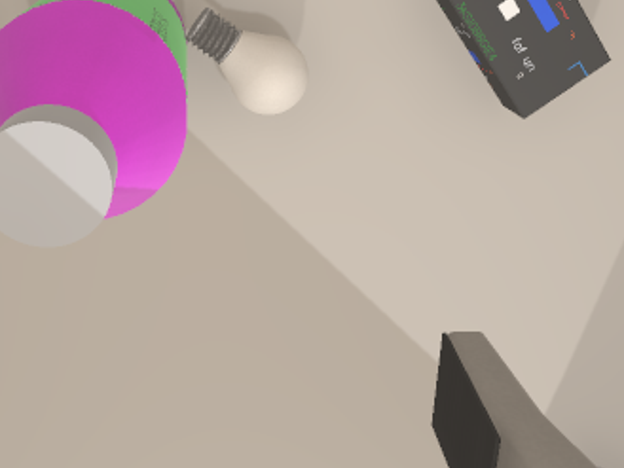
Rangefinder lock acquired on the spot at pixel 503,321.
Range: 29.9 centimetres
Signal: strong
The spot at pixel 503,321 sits 29.9 centimetres from the camera.
